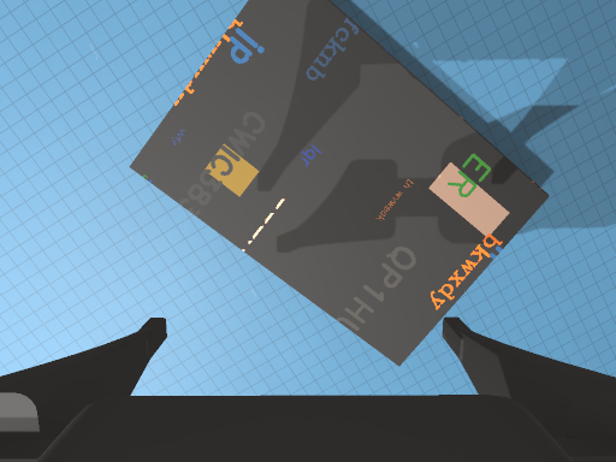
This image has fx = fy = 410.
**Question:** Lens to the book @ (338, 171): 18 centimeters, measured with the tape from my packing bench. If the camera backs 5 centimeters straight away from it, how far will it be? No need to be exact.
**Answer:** 23 centimeters

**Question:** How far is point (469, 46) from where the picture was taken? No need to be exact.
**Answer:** 19 centimeters

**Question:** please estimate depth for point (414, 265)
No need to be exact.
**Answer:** 19 centimeters

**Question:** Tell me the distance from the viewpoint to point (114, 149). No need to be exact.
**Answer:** 19 centimeters

